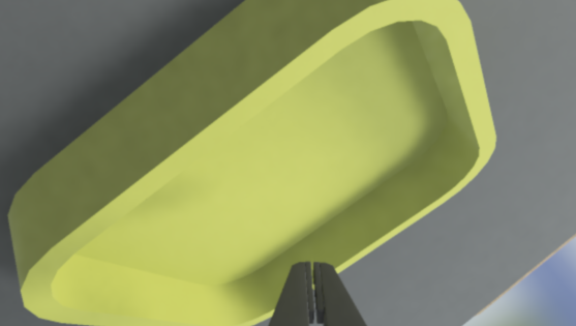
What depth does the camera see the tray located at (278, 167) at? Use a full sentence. Measured from the camera, the tray located at (278, 167) is 5.8 in away.
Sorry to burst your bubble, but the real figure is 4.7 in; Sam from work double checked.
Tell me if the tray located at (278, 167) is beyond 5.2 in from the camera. Nope.
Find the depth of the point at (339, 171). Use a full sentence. In camera coordinates, the point at (339, 171) has a depth of 5.3 in.
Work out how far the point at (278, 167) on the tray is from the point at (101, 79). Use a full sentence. As the crow flies, the point at (278, 167) on the tray to the point at (101, 79) is 2 in.
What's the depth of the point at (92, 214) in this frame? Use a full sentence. The distance between the lens and the point at (92, 214) is 3.1 in.
